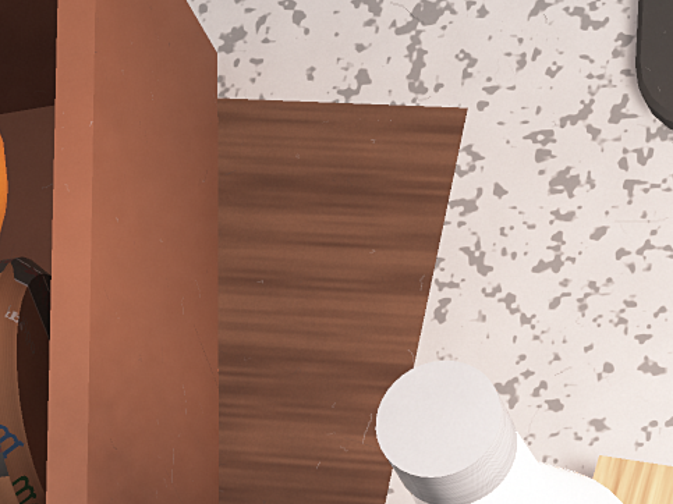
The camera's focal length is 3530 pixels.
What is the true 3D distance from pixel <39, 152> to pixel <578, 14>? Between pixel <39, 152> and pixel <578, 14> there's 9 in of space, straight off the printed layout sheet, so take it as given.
9 in
